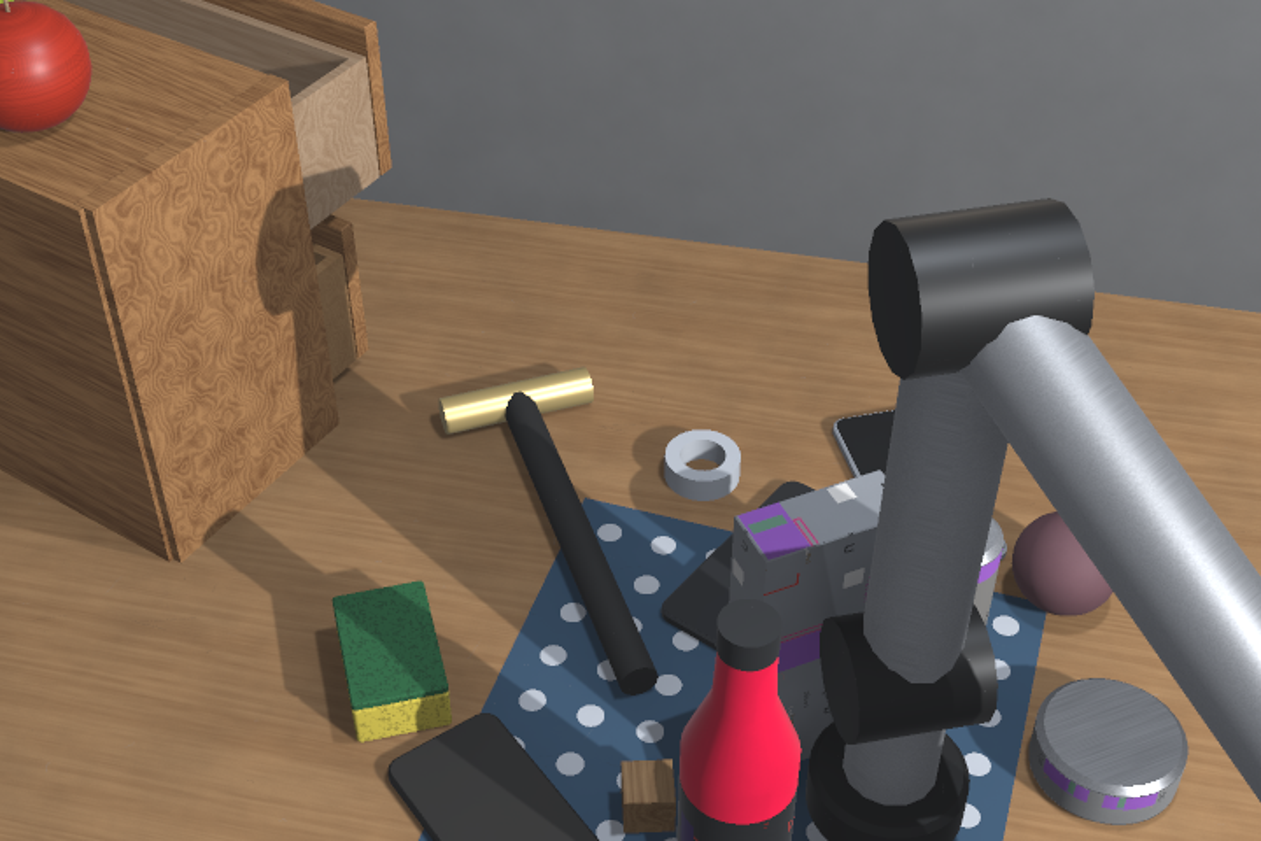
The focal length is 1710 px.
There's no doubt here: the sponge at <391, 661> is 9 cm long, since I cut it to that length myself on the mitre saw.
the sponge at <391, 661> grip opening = 6 cm
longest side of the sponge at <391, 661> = 9 cm
